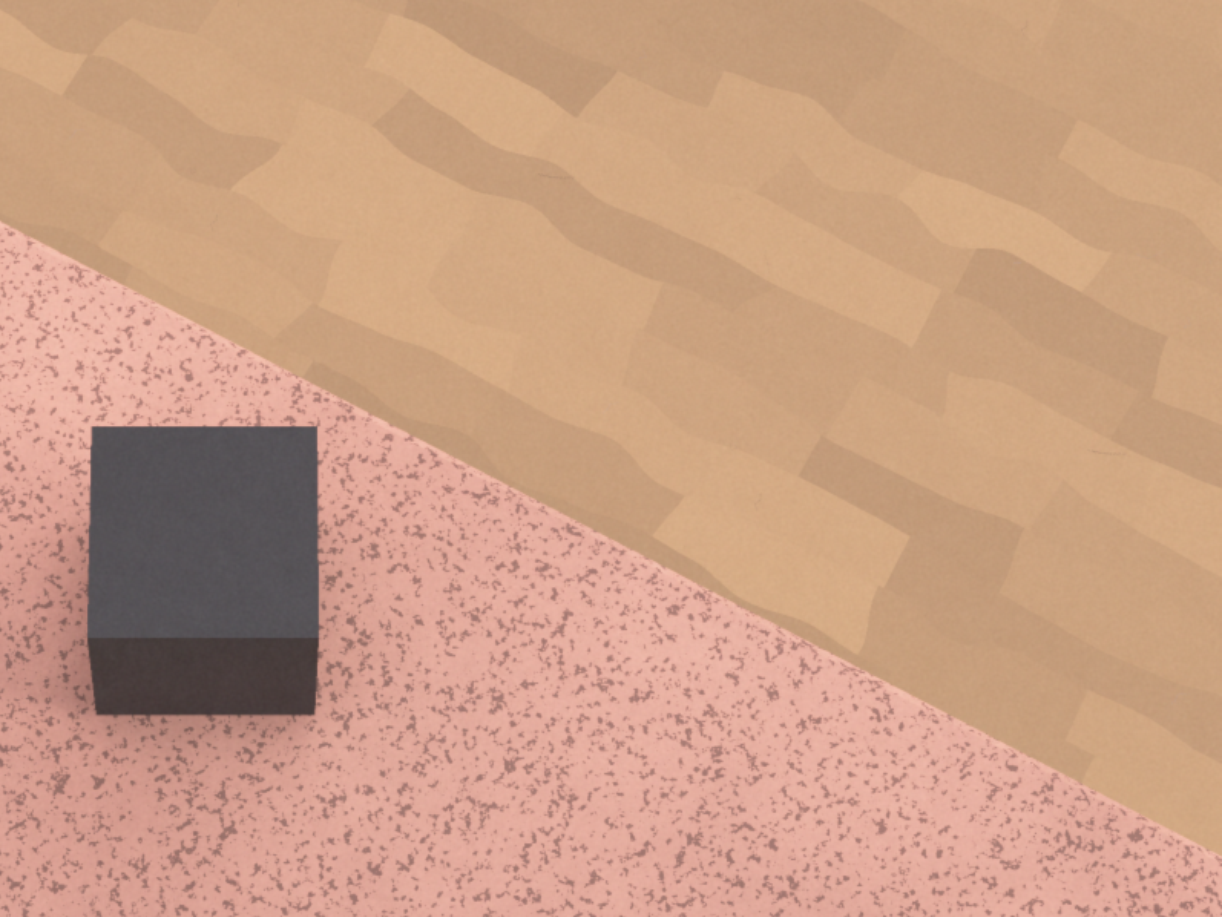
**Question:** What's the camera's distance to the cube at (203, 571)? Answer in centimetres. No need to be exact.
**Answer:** Maybe 59 cm.

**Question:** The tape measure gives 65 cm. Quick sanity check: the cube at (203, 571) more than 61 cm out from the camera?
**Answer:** Yes

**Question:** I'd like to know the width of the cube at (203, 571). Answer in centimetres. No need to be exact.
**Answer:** 4 cm

